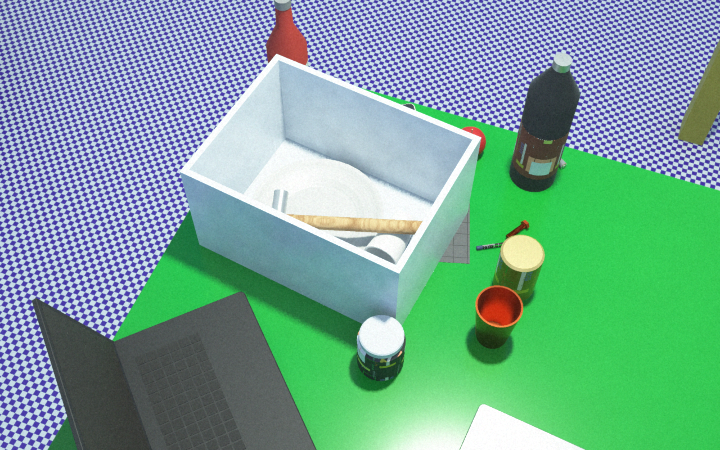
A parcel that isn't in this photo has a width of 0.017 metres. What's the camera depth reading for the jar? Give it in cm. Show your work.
Actual span ≈ 7.5 cm
Edge pixels: (357, 348), (404, 348)
Span in the image = 404 − 357 = 47 px
Focal length ≈ 900 px
Distance from the camera = focal length × actual span / span in the image = 900 × 7.5 / 47 = 143.6 cm
